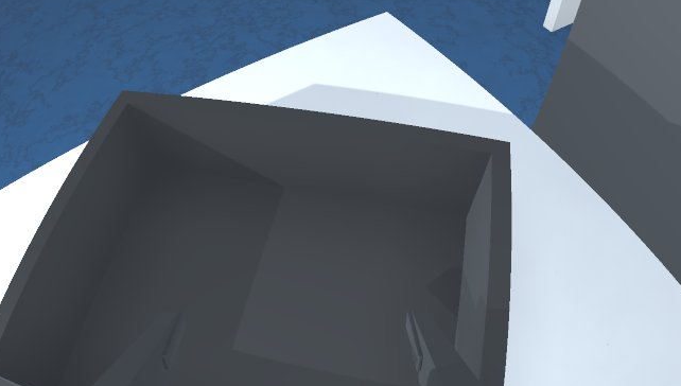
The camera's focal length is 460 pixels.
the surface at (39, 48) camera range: 160.6 centimeters.
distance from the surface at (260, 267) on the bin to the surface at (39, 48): 199.2 centimeters.
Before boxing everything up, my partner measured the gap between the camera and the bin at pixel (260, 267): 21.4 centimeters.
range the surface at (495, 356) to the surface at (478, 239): 5.9 centimeters.
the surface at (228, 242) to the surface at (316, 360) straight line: 7.4 centimeters.
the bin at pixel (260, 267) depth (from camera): 21.4 centimeters.
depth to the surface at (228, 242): 22.2 centimeters.
